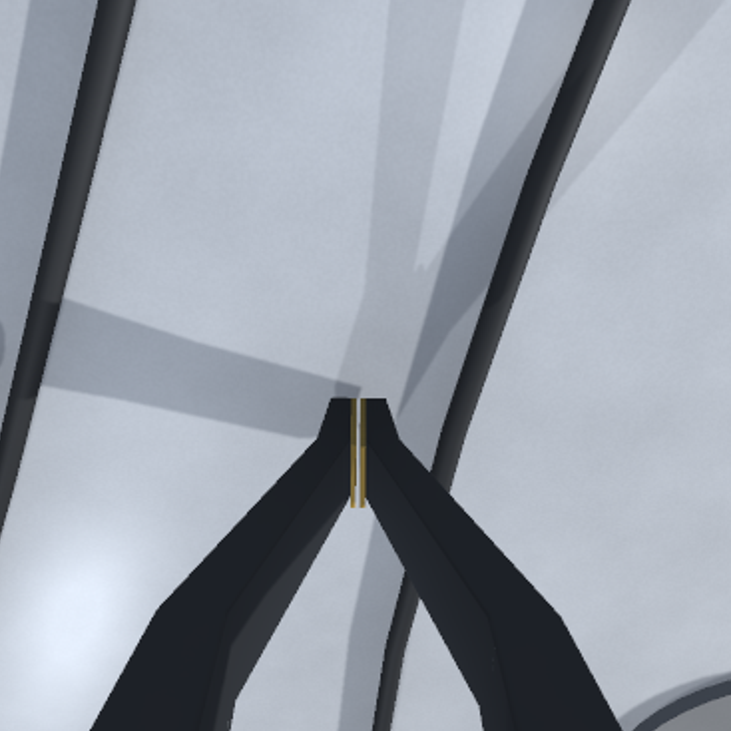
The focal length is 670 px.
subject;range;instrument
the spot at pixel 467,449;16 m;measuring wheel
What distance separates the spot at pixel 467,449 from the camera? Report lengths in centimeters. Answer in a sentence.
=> About 15.6cm, going by the photo. Is 16 m a typo?
